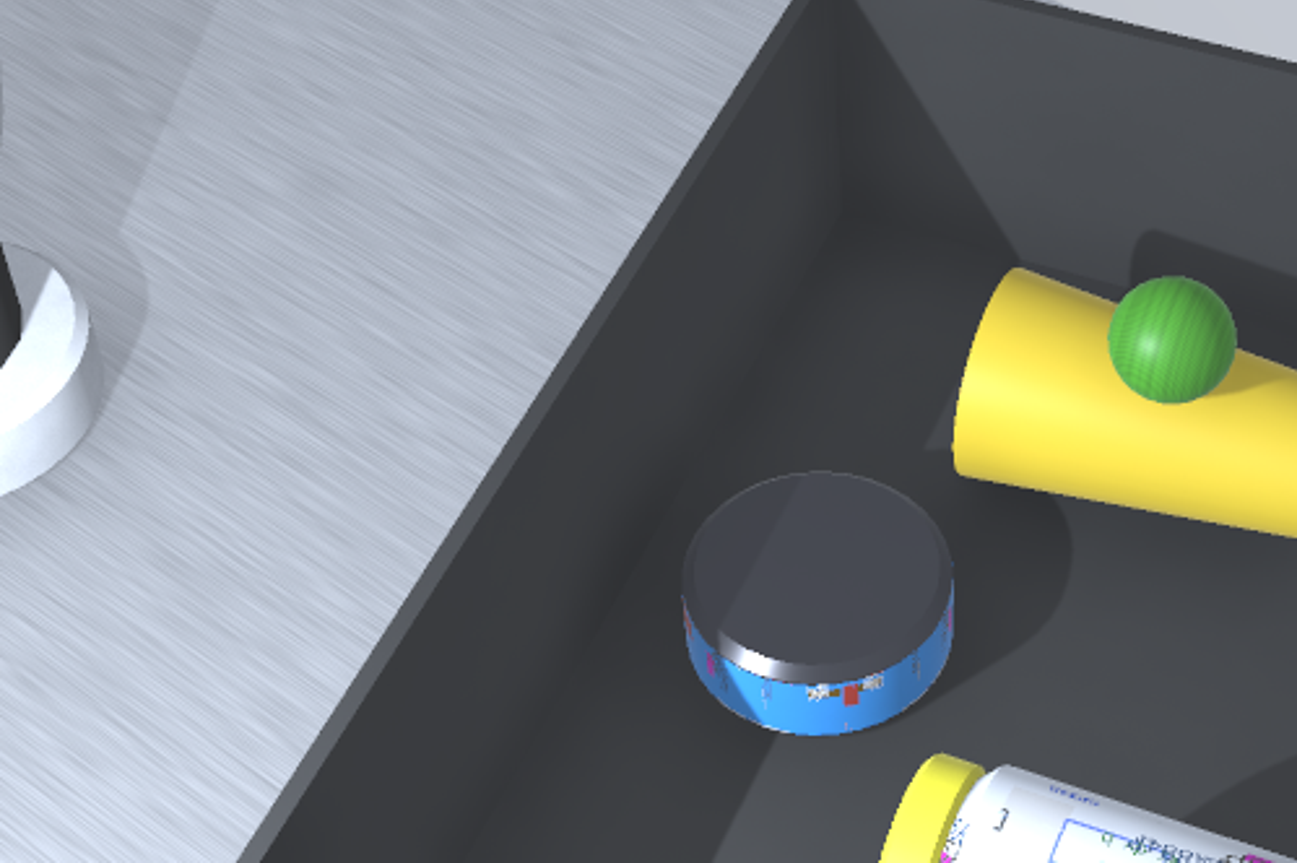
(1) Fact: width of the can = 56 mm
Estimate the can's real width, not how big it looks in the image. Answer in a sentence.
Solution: In reality, the can is 56 mm wide.
